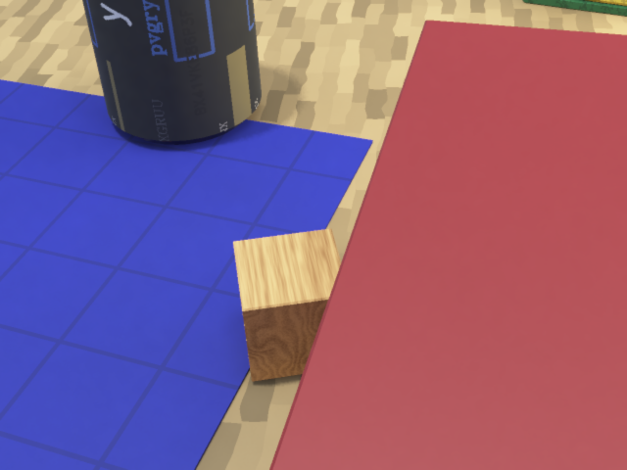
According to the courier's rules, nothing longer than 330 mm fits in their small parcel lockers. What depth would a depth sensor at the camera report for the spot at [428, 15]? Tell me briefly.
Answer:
About 493 mm.
